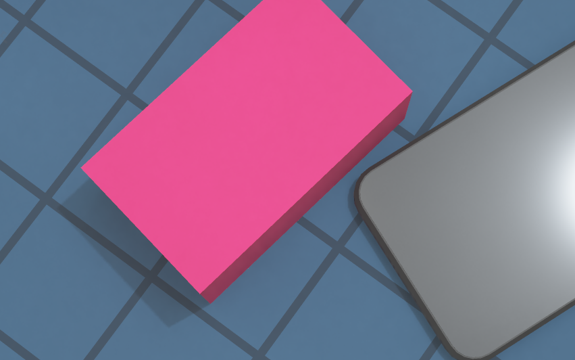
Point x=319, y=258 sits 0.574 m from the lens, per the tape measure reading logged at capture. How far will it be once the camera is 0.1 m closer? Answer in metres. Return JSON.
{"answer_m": 0.474}
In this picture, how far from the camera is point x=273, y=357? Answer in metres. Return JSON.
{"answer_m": 0.567}
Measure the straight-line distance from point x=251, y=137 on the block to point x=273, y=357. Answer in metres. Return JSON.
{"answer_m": 0.103}
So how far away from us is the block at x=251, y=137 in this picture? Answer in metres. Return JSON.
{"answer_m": 0.532}
